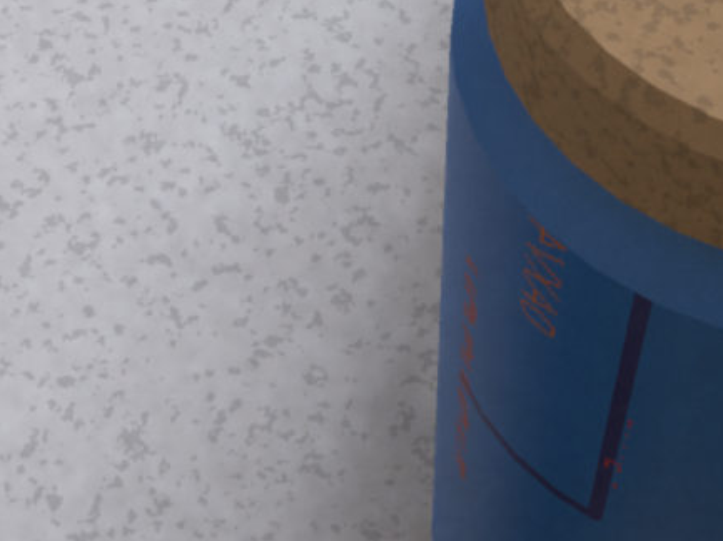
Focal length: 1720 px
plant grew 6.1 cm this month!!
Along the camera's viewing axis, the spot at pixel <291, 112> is 30.5 cm out.
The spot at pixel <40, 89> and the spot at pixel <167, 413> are 7.1 cm apart.
